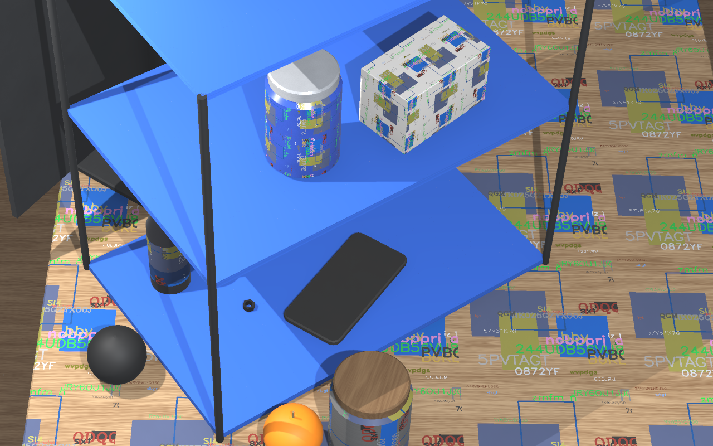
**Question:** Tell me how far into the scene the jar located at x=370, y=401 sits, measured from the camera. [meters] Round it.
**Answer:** Approximately 1.8 m

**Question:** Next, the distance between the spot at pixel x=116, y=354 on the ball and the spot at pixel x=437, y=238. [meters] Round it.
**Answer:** Approximately 0.4 m

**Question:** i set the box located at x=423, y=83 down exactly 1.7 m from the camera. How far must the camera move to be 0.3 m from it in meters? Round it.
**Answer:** 1.4 m

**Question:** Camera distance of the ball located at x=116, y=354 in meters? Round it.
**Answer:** Approximately 1.8 m

